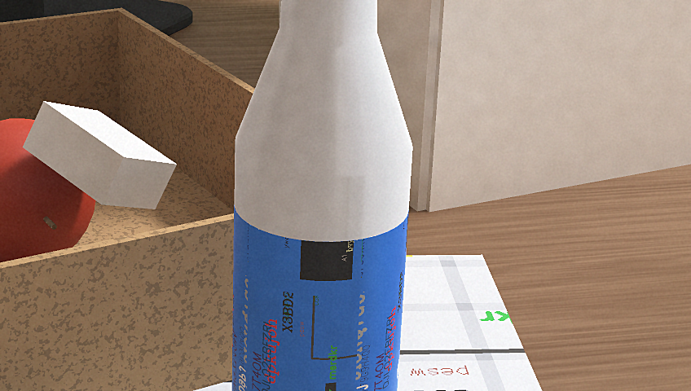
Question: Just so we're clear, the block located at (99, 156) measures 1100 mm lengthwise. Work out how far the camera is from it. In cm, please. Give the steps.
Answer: 1100 mm can't be right, so I'll go by the picture.
Real span ≈ 6.5 cm
Opposite edges: (37, 115), (159, 198)
Span in the image = √((159 − 37)² + (198 − 115)²) = 148 px
Focal length ≈ 1410 px
Distance = focal length × real span ÷ span in the image = 1410 × 6.5 ÷ 148 = 61.9 cm
